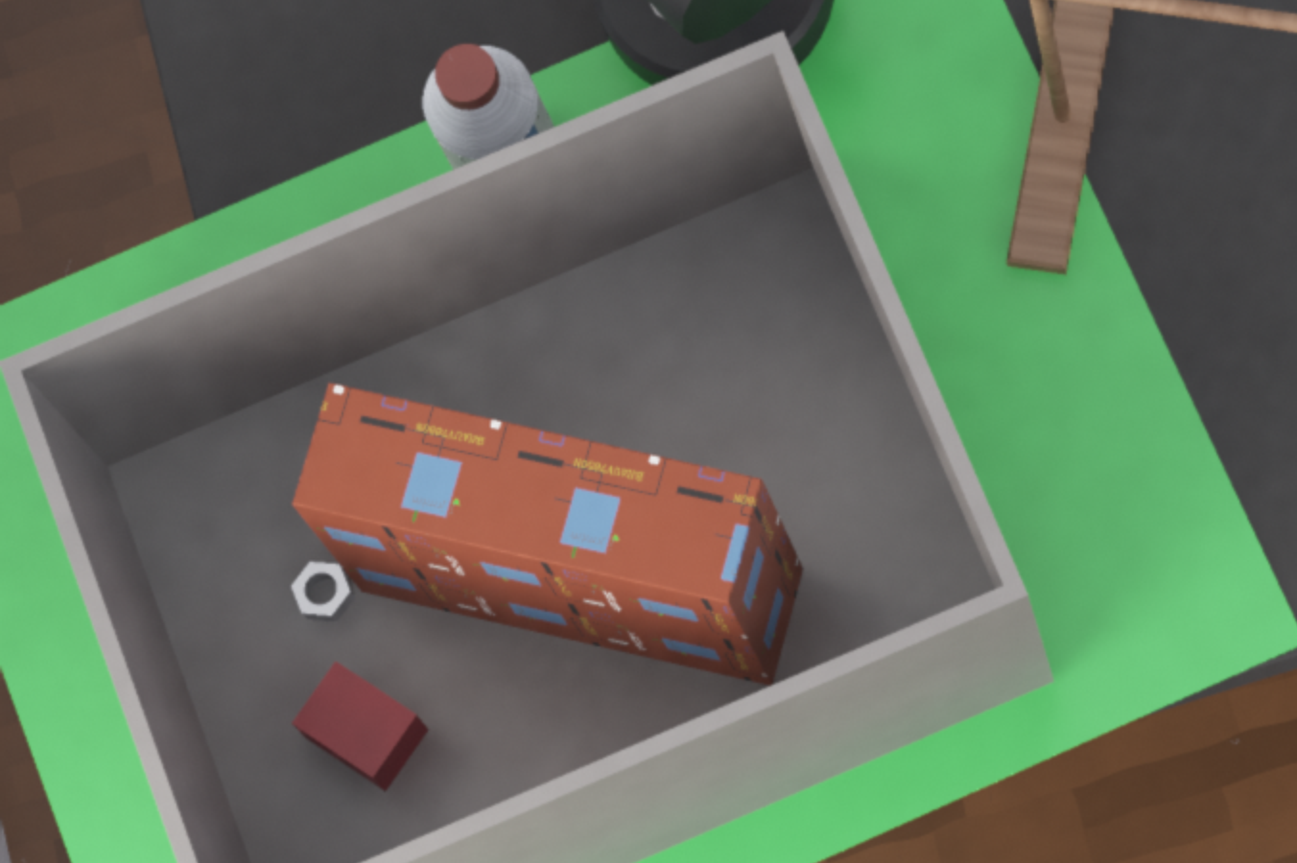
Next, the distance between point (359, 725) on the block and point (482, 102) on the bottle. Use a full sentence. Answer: A string stretched from point (359, 725) on the block to point (482, 102) on the bottle would measure 0.31 m.
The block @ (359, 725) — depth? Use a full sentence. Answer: The distance from the camera to the block @ (359, 725) is 2.44 m.
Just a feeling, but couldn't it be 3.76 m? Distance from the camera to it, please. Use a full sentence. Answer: The distance between the lens and the block @ (359, 725) is 2.44 m.
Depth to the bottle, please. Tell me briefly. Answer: The camera depth at the bottle is 2.48 m.
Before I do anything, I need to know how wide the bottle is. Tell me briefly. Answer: The width of the bottle is 0.05 m.
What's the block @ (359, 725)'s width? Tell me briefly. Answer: The block @ (359, 725) has a width of 0.04 m.
